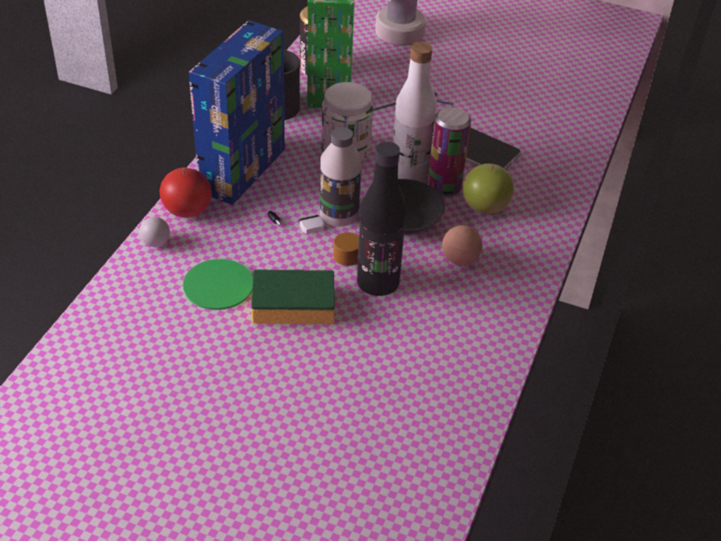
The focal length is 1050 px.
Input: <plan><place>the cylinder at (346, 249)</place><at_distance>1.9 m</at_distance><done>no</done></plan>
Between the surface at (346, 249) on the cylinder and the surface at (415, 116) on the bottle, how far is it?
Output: About 0.22 m.
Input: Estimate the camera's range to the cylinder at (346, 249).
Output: About 1.47 m.
